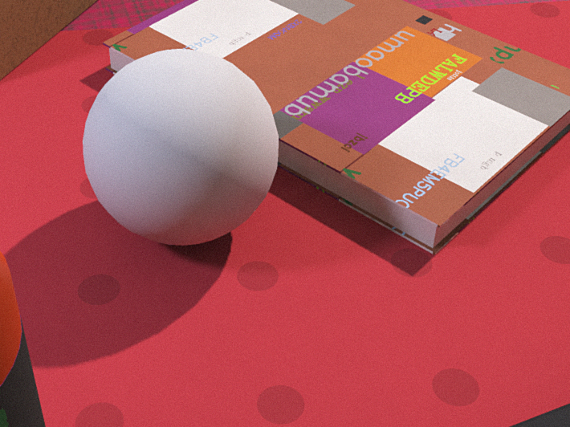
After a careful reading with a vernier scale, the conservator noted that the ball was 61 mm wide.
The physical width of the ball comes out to 61 mm.
